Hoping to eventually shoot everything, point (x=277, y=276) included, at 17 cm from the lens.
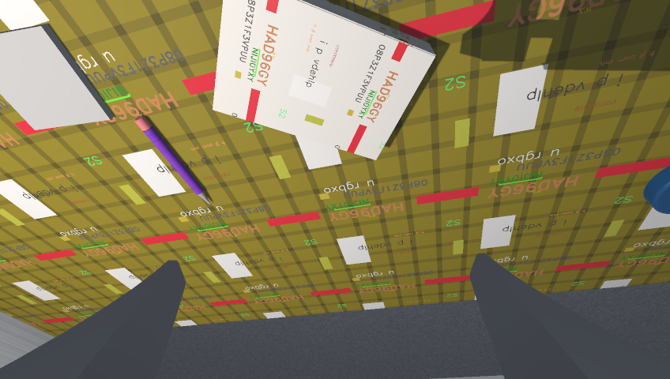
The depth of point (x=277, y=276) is 57.5 cm.
